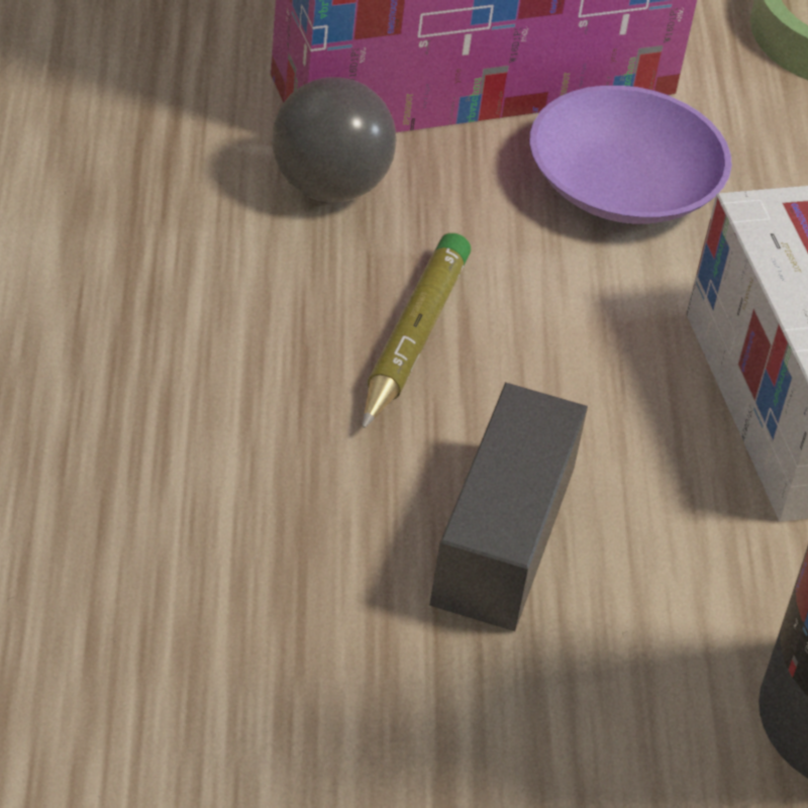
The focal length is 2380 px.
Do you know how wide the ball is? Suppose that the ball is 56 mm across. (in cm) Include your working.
True span ~ 5.6 cm (given)
So the width is 5.6 cm.
